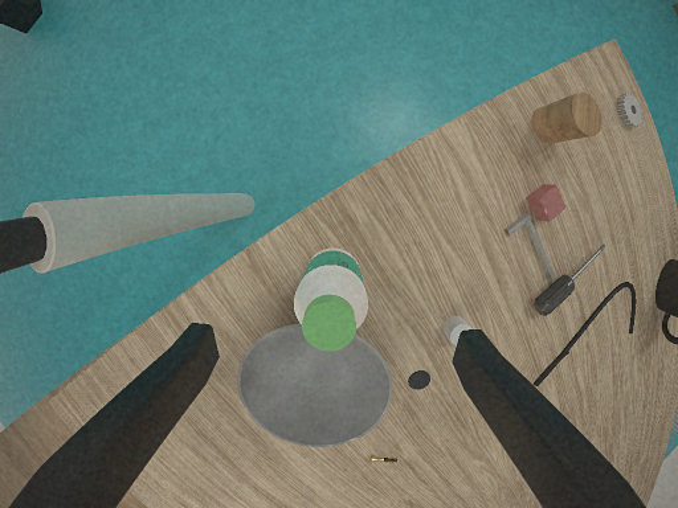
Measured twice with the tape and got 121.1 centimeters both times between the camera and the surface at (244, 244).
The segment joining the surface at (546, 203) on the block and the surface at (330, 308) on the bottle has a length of 22.5 centimeters.
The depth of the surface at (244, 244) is 121.1 centimeters.
